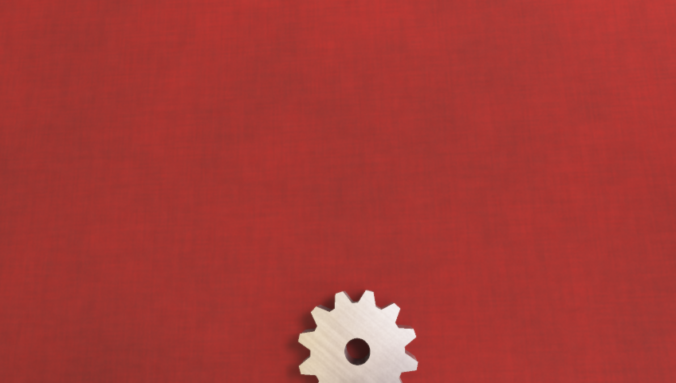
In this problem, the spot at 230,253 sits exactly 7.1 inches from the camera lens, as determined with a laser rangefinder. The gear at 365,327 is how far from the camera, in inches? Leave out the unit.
6.2
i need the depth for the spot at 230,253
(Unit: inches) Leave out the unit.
7.1
